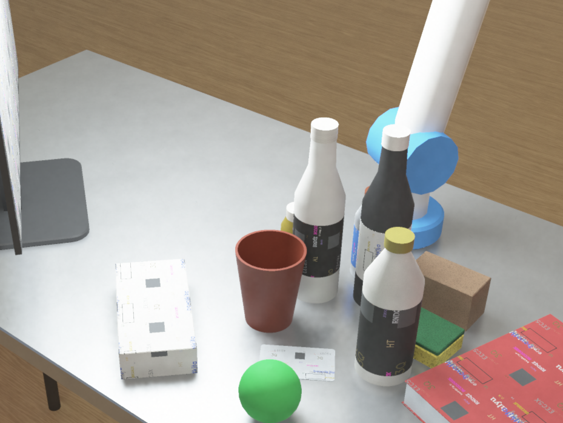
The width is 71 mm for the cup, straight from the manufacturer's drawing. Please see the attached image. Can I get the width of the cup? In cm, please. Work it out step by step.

True span ≈ 7.1 cm (given)
So the width is 7.1 cm.
